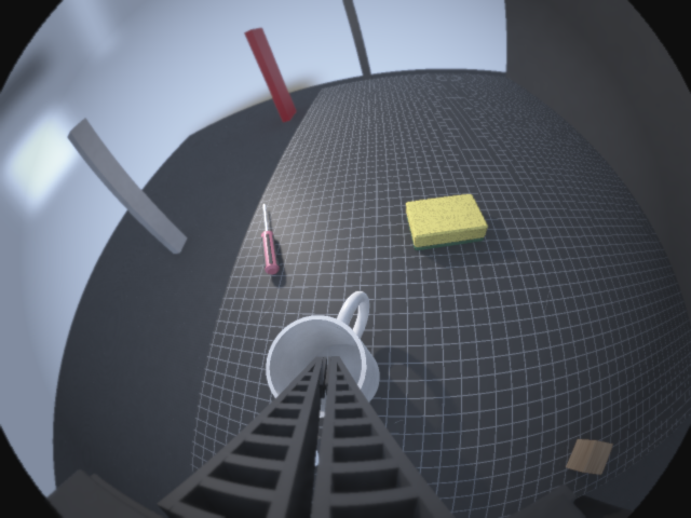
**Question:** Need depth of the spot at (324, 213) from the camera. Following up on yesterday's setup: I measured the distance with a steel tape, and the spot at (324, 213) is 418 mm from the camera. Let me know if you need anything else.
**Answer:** The z-distance from the camera to the spot at (324, 213) is 418 mm.

